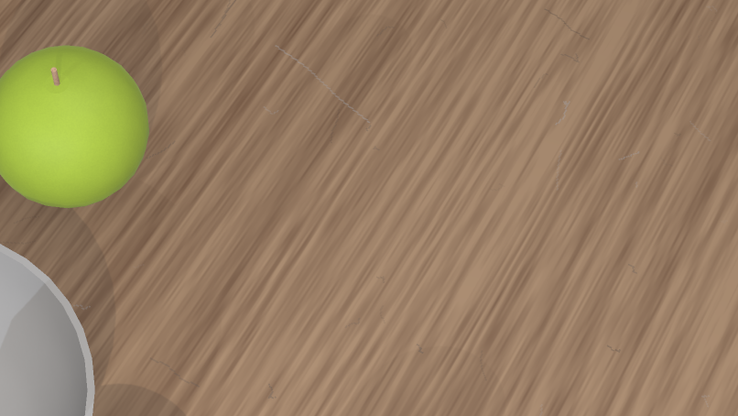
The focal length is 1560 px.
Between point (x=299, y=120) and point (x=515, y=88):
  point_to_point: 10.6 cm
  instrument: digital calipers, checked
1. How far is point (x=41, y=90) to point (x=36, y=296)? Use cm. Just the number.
9
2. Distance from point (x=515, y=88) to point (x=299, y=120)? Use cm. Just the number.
10.6
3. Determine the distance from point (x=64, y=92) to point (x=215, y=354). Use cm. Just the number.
13.1
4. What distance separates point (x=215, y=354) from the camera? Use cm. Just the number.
68
